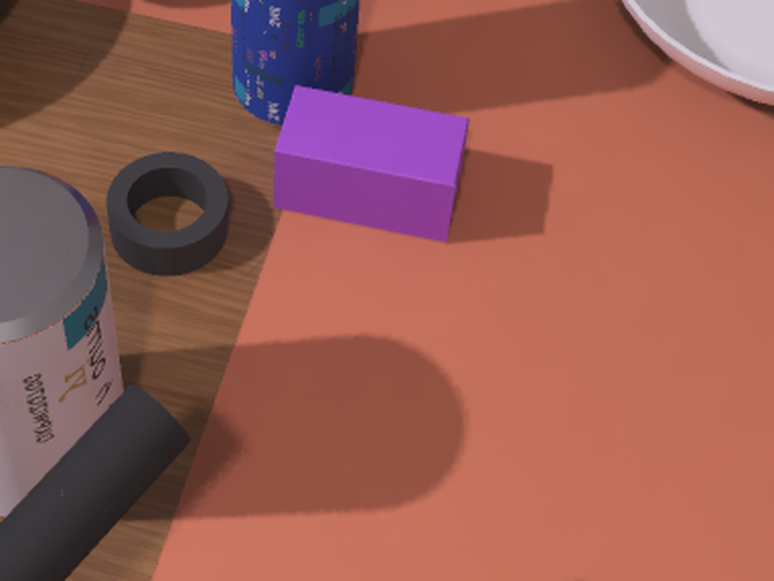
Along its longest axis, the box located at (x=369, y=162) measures 3 inches.
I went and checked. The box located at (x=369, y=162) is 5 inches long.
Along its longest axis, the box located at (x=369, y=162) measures 5 inches.
